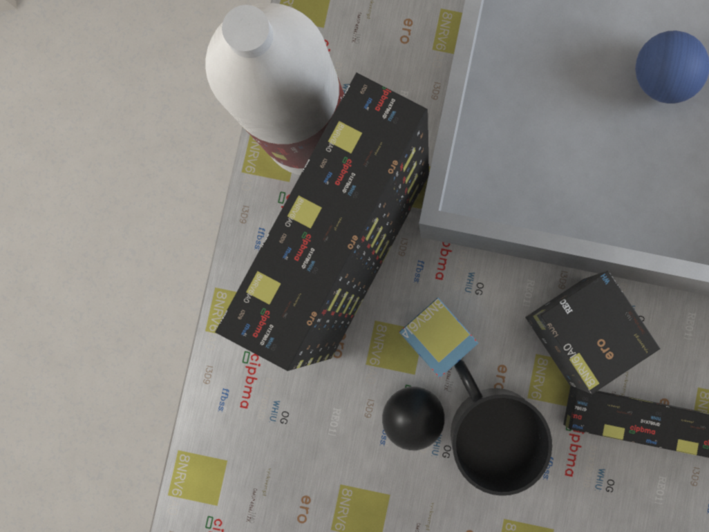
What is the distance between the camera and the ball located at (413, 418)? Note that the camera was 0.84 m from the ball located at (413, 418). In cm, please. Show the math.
Distance = 84.0 cm (given)
There's nothing to calculate: the depth is 84.0 cm.
